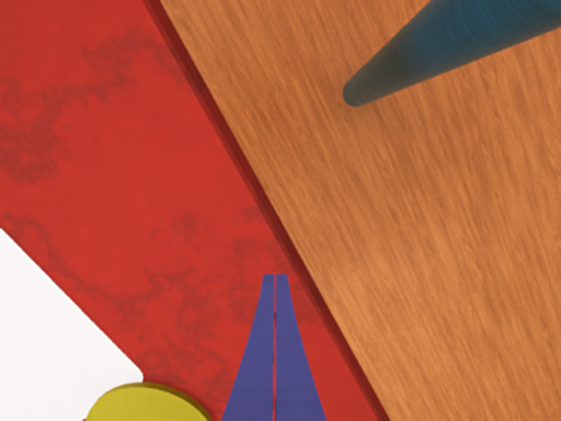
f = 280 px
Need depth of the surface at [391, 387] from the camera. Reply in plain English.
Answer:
About 120 centimeters.
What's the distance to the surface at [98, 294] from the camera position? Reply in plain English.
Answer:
It's roughly 16.7 centimeters from the lens.
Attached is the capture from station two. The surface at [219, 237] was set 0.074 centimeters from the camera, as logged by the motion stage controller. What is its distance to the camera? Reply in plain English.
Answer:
It looks closer to 15.4 centimeters, so I'd double-check that 0.074 centimeters.
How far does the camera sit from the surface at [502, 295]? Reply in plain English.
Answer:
The surface at [502, 295] sits about 106.3 centimeters away.
